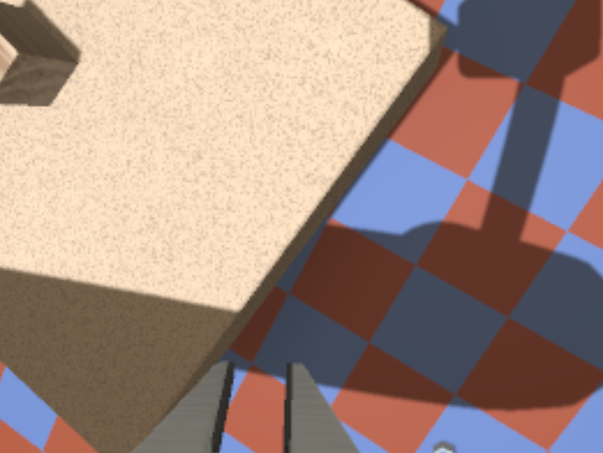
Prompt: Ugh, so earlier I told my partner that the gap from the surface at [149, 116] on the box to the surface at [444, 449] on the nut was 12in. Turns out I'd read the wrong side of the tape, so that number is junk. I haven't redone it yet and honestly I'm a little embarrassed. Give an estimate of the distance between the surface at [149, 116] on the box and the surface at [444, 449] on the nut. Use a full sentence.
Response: The Euclidean distance from the surface at [149, 116] on the box to the surface at [444, 449] on the nut measures 7.9in.

